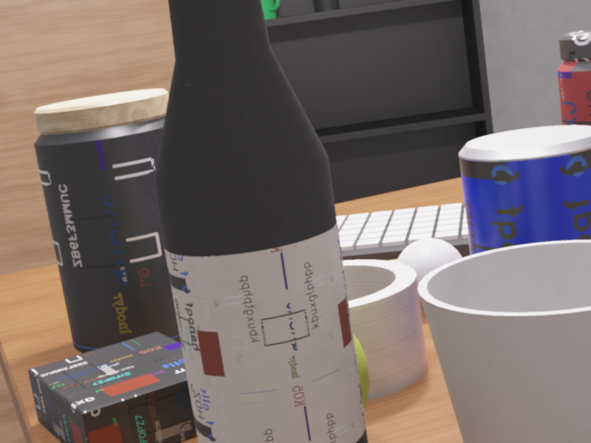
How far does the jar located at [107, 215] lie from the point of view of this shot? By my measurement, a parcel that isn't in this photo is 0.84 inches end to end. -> 23.8 inches
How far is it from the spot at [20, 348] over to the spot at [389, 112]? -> 79.9 inches
